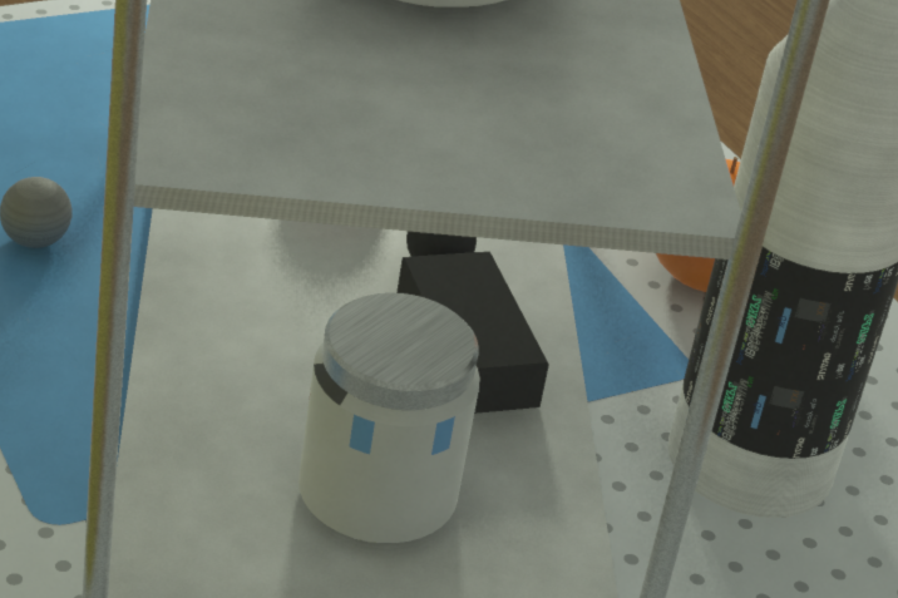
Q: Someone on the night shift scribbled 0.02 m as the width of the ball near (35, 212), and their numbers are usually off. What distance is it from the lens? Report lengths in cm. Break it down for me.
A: True size ≈ 3.8 cm
Edges: (0, 212), (70, 212)
Size in the image = 70 − 0 = 70 px
Focal length ≈ 2020 px
Depth = focal length × true size ÷ size in the image = 2020 × 3.8 ÷ 70 = 109.7 cm
